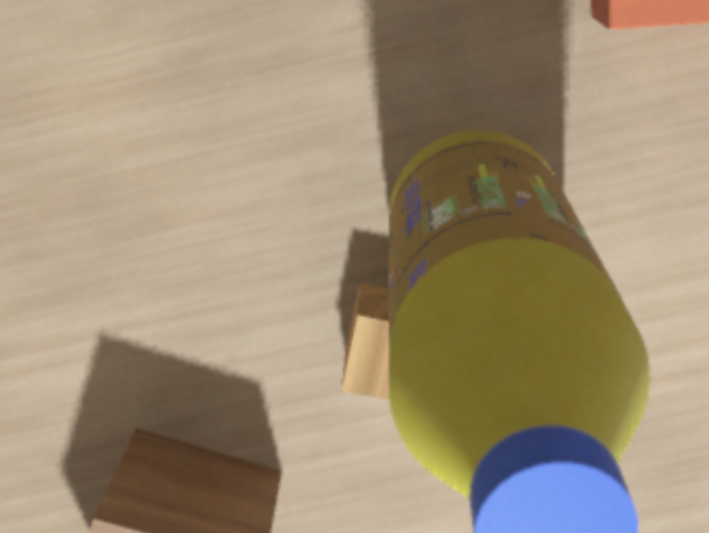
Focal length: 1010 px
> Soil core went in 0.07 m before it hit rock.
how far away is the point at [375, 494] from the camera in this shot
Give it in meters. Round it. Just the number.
0.4
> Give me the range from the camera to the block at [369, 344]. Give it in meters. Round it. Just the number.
0.34
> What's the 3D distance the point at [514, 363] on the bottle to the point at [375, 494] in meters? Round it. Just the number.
0.2
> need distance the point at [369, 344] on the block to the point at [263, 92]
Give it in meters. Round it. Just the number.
0.09
